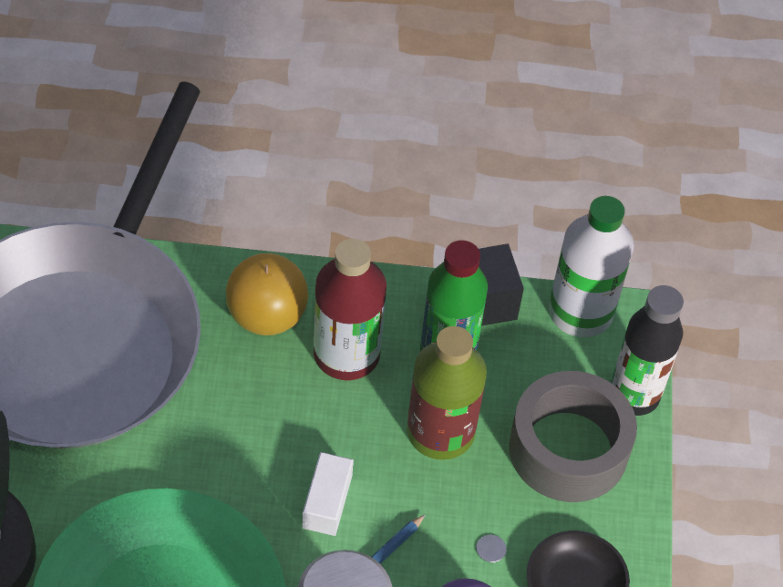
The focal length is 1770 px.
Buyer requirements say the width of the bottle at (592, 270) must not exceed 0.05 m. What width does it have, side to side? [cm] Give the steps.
Distance from the camera ≈ 155.2 cm
Edges: (560, 258), (625, 274)
Apparent size = √((625 - 560)² + (274 - 258)²) = 67 px
Physical size = distance from the camera × apparent size / focal length = 155.2 × 67 / 1770 = 5.9 cm
